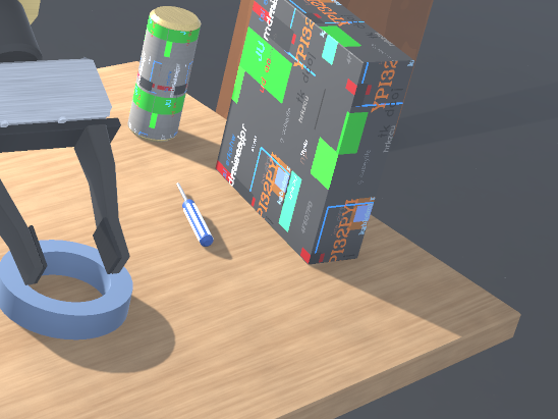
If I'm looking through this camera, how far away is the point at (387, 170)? 136.9 inches, roughly.
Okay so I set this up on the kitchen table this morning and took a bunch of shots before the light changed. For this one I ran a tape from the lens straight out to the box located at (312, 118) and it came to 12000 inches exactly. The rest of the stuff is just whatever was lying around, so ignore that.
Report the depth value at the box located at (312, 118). I think there's been a mix-up: it looks like 54.1 inches, not 12000 inches.
